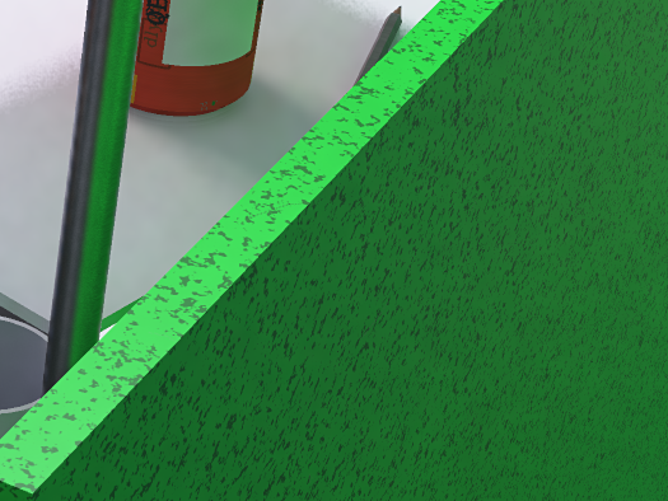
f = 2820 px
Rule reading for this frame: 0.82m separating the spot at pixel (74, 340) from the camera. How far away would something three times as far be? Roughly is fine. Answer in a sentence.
Going by the figure you gave, it's 2.46m.

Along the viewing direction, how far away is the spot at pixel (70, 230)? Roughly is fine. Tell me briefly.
0.8m.

